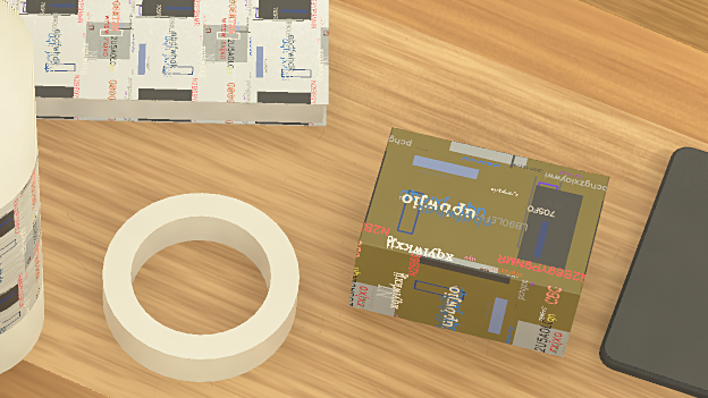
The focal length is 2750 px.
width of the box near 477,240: 0.12 m.
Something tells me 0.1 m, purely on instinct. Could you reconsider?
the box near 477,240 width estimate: 0.12 m.
